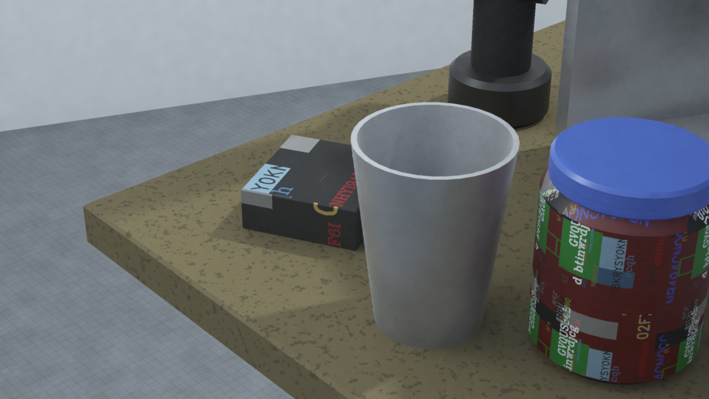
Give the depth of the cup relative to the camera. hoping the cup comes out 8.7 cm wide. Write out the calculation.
Actual span ≈ 7.1 cm
Opposite edges: (360, 209), (499, 238)
Apparent span = sqrt((499 - 360)^2 + (238 - 209)^2) = 142 px
Focal length ≈ 1230 px
Depth = focal length * actual span / apparent span = 1230 * 7.1 / 142 = 61.5 cm
